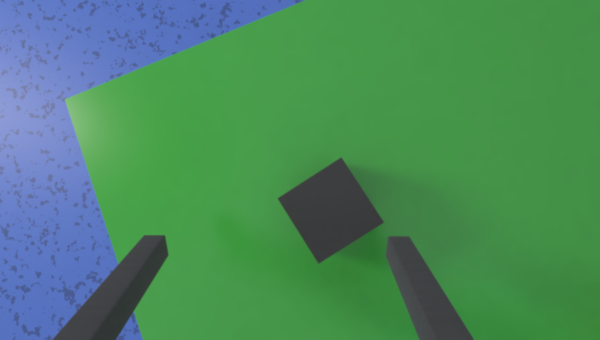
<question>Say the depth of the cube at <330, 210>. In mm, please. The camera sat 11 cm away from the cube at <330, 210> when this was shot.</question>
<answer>110 millimetres.</answer>
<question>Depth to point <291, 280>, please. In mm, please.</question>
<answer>Around 136 millimetres.</answer>
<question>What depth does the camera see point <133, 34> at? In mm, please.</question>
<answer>Around 148 millimetres.</answer>
